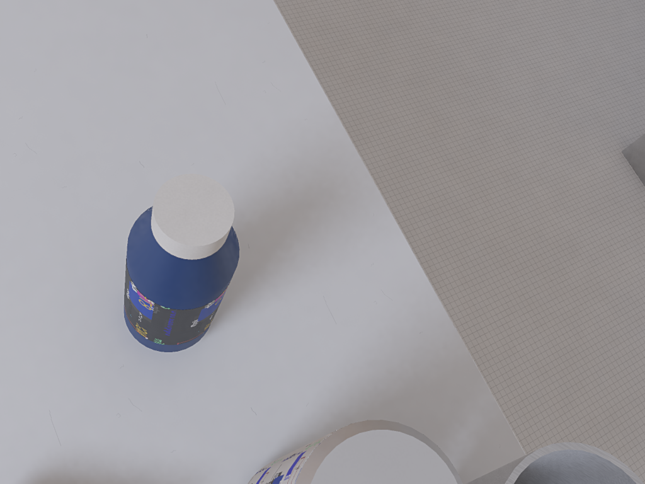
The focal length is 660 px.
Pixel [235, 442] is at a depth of 13.1 in.
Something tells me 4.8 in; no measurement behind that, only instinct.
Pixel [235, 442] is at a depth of 13.1 in.
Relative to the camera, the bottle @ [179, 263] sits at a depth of 10 in.
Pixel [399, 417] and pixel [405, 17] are 56 in apart.
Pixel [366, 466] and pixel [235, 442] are 5 in apart.
